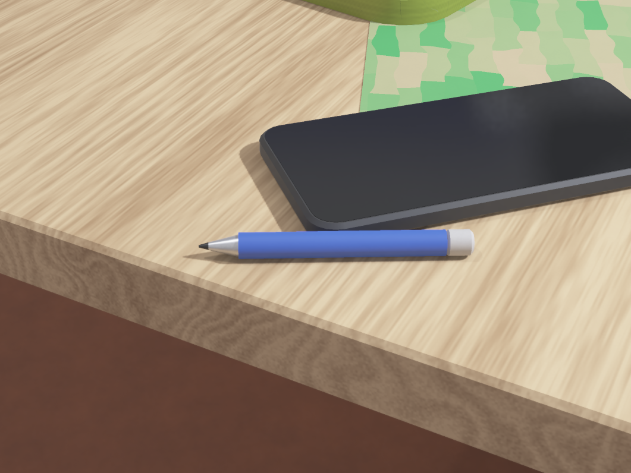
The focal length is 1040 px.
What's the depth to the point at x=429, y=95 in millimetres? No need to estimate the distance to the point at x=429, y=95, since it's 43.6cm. 436 millimetres
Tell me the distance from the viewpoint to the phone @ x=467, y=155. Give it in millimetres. approximately 379 millimetres
